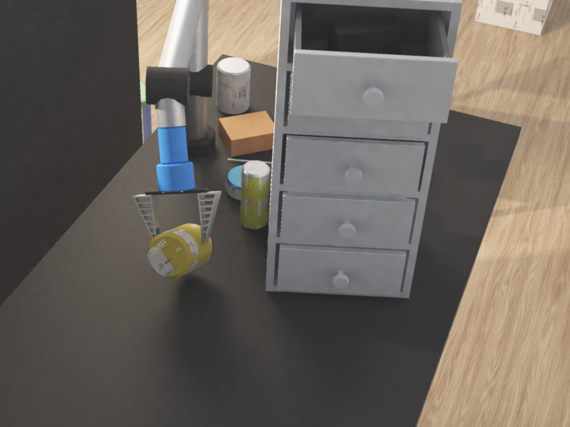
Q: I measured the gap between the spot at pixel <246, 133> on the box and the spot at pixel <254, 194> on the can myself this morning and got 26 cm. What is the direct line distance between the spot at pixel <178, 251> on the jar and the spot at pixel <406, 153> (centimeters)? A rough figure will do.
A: About 40 cm
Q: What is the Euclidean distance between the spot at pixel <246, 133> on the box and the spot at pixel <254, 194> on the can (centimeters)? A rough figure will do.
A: 26 cm
